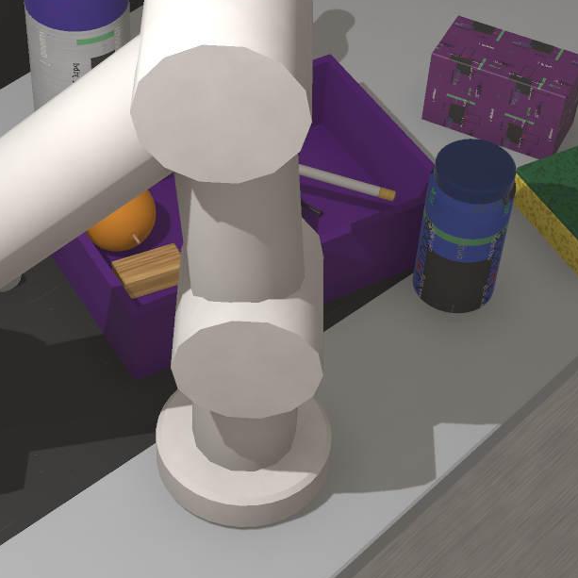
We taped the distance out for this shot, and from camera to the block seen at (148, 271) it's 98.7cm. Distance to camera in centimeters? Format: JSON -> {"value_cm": 98.7}
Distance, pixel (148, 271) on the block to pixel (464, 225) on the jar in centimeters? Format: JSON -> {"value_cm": 20.3}
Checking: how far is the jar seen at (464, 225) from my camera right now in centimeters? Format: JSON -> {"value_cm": 94}
